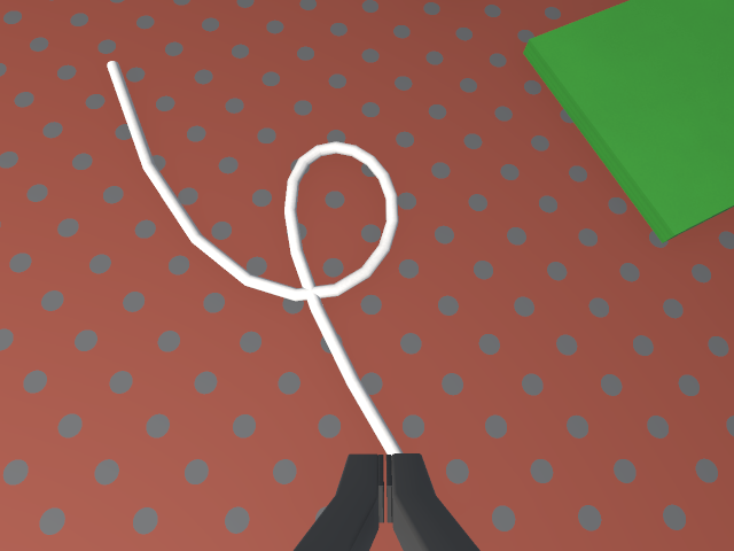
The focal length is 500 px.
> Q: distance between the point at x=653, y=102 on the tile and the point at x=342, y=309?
Around 147 mm.
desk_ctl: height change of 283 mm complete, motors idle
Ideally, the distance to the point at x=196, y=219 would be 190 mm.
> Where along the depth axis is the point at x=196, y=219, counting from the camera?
Around 179 mm.
